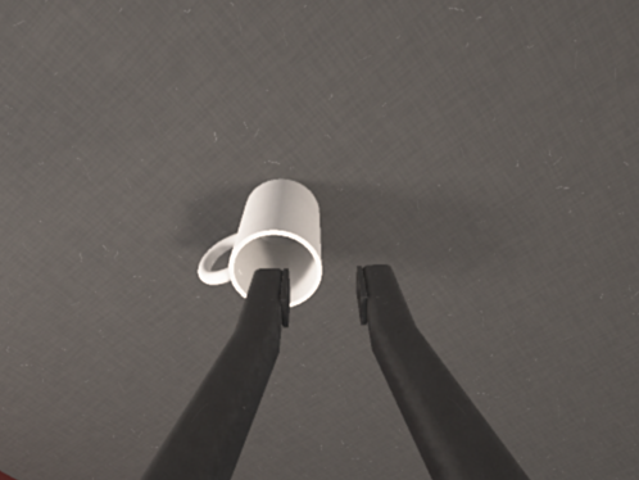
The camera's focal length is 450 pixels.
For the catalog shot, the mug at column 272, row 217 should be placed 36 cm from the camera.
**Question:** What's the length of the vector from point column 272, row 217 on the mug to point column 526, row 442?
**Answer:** roughly 46 cm

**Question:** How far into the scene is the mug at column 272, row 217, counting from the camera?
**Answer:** roughly 32 cm

